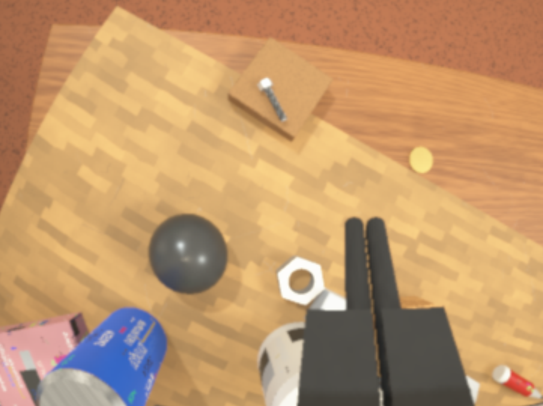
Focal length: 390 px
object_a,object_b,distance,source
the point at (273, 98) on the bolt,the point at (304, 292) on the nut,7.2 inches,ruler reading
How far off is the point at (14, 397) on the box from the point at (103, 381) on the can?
8.7 inches

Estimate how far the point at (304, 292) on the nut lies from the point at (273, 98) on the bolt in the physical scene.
7.2 inches

